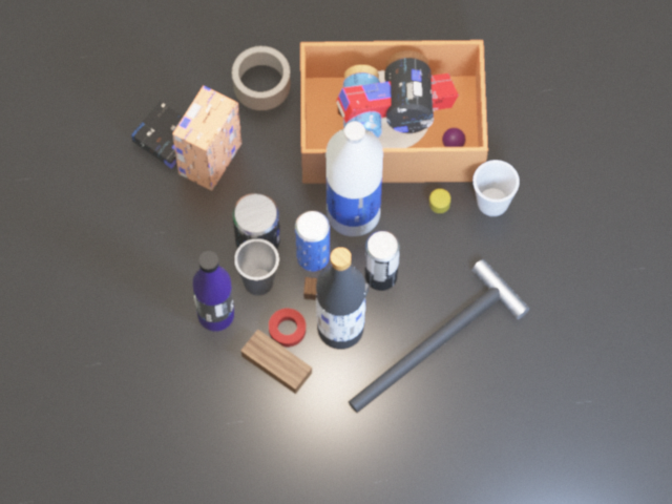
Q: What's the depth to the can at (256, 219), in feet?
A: Its depth is about 12.1 feet.
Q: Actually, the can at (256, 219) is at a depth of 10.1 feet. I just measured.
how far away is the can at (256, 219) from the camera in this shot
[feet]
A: 10.1 feet, going by the figure you gave.
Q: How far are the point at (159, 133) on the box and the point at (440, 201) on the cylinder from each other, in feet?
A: I get 1.3 feet.
